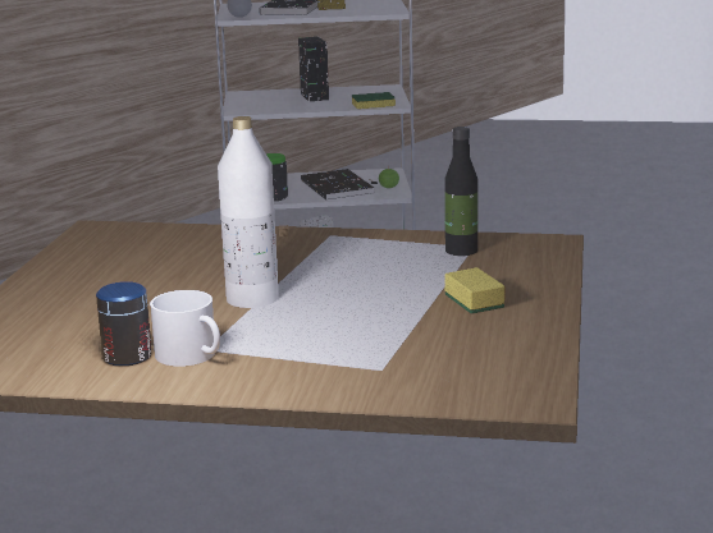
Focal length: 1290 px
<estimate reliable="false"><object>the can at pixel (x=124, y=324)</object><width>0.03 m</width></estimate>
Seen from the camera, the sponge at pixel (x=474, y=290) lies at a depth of 2.08 m.
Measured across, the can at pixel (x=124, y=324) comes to 0.07 m.
